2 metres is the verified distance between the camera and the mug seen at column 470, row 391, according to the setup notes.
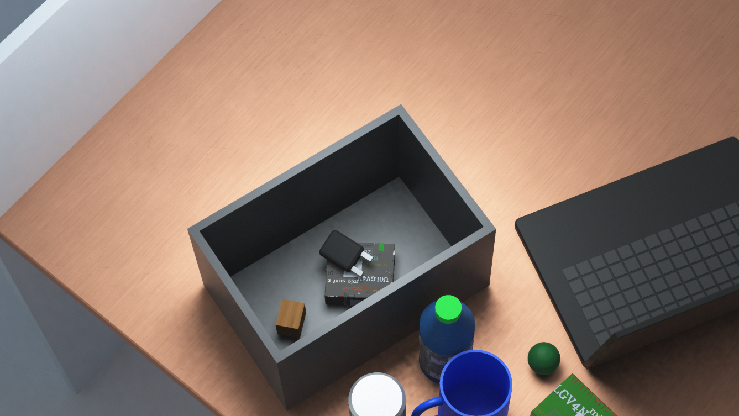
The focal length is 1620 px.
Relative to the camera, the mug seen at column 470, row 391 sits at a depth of 2 metres.
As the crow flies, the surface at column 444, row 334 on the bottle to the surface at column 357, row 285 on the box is 0.19 metres.
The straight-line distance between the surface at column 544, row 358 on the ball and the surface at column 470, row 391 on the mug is 0.1 metres.
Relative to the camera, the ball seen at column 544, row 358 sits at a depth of 1.98 metres.
